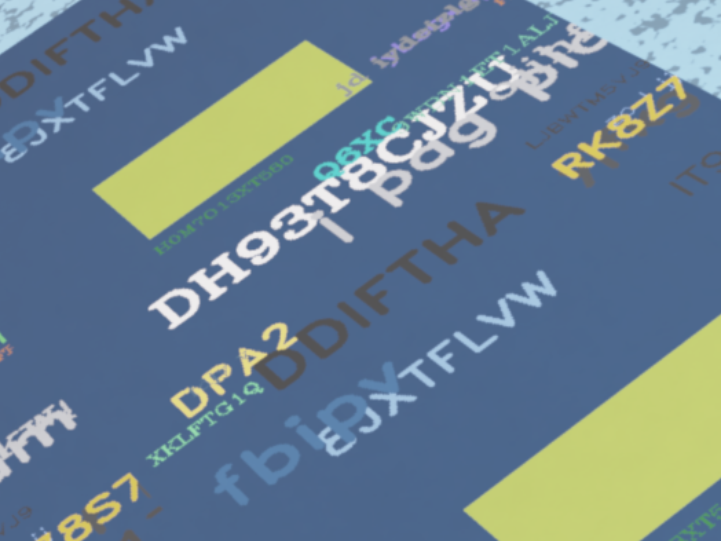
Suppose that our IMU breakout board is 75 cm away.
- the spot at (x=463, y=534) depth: 21 cm
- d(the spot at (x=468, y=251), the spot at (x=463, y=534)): 4 cm
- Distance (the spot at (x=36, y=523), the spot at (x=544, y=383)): 6 cm
